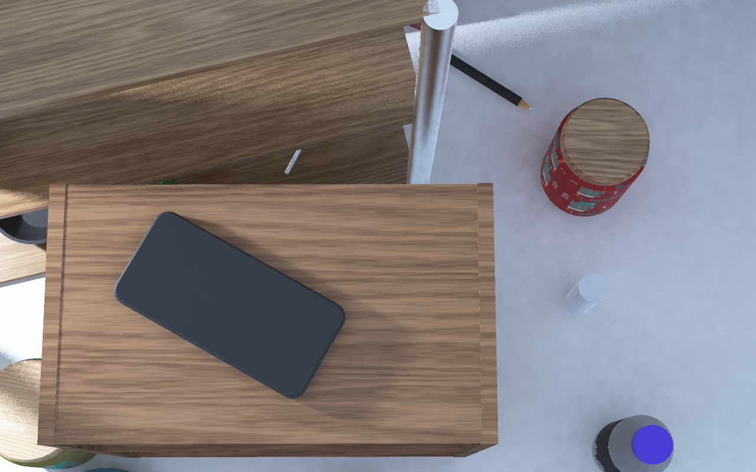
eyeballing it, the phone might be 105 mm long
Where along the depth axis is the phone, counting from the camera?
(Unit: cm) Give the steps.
True span ≈ 14.1 cm
Opposite edges: (136, 250), (324, 357)
Span in the image = √((324 − 136)² + (357 − 250)²) = 216 px
Focal length ≈ 1300 px
Distance from the camera = focal length × true span / span in the image = 1300 × 14.1 / 216 = 84.9 cm
